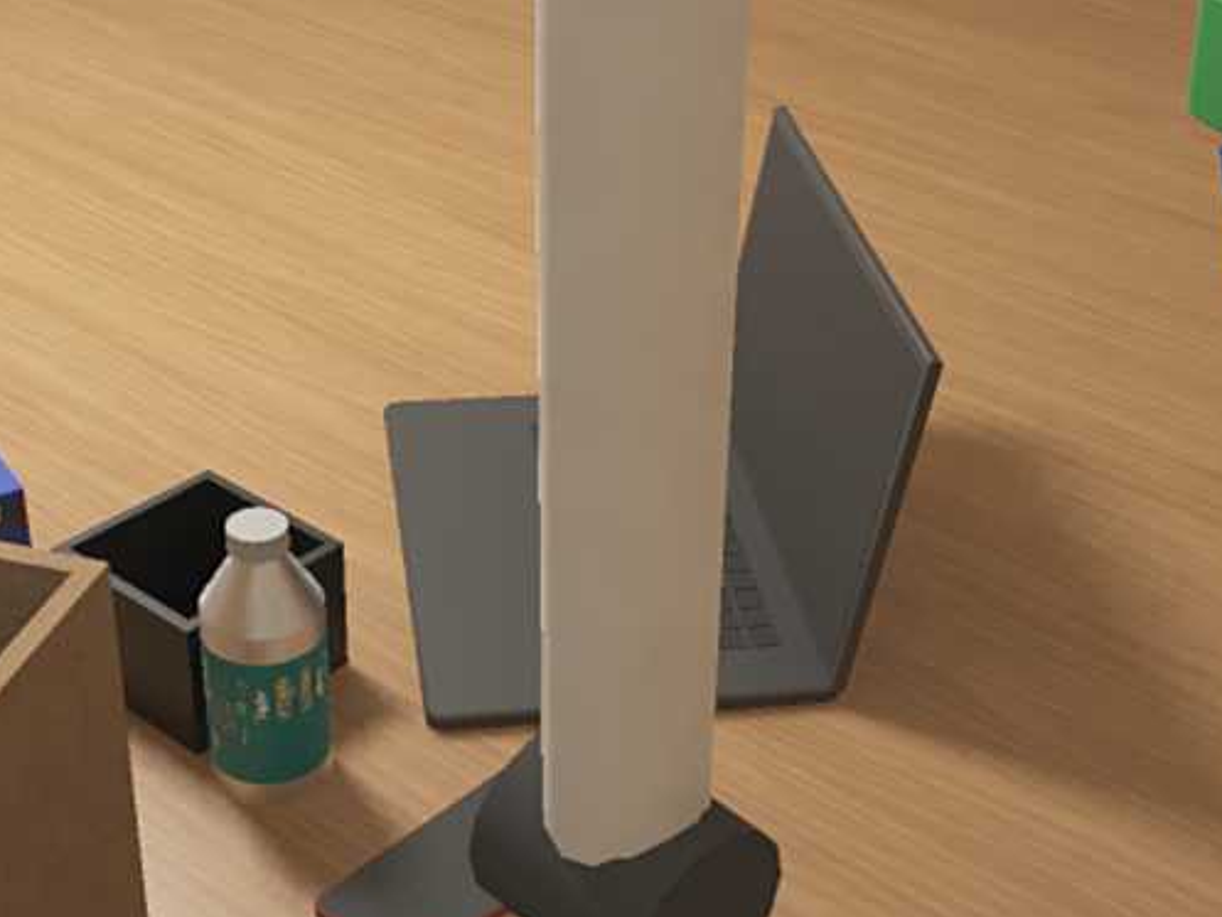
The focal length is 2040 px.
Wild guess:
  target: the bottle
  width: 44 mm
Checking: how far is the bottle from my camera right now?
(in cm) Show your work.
Actual span ≈ 6.0 cm
Opposite edges: (204, 660), (324, 654)
Span in pixels = sqrt((324 - 204)^2 + (660 - 654)^2) = 120 px
Depth = focal length * actual span / span in pixels = 2040 * 6.0 / 120 = 102.0 cm
